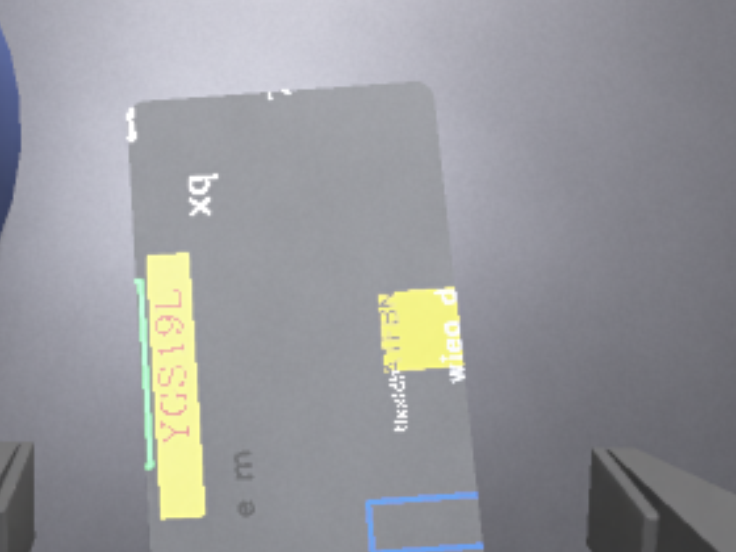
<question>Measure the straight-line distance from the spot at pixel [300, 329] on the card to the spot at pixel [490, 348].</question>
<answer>1.3 inches</answer>
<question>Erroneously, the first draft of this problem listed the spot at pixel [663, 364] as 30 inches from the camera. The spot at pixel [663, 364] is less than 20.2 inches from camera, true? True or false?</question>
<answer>true</answer>
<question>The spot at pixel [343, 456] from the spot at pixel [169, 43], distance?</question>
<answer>3 inches</answer>
